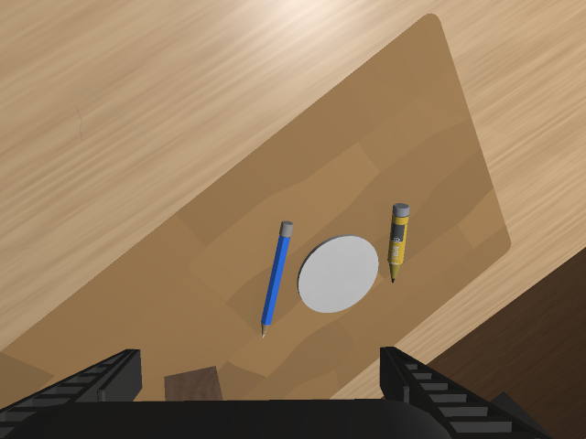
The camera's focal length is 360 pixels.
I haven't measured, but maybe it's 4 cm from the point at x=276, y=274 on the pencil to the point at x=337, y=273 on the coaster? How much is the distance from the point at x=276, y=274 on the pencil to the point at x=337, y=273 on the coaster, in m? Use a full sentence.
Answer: A straight line from the point at x=276, y=274 on the pencil to the point at x=337, y=273 on the coaster would be 0.068 m long.
